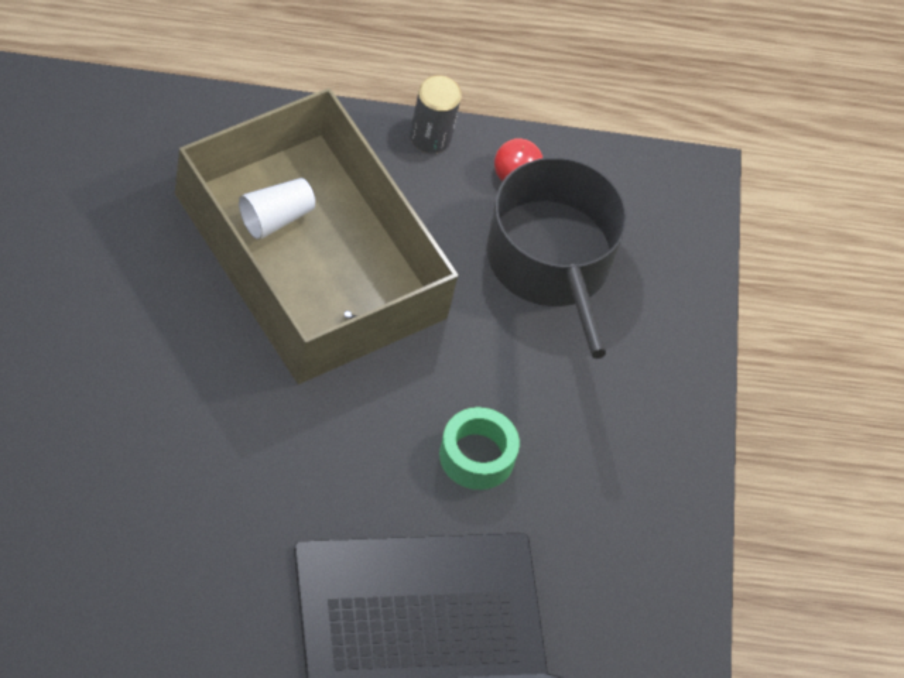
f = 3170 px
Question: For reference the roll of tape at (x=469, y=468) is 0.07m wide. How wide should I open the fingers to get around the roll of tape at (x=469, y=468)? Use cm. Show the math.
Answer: True size ≈ 7.0 cm (your figure)
No estimate is needed, so the answer is 7.0 cm.
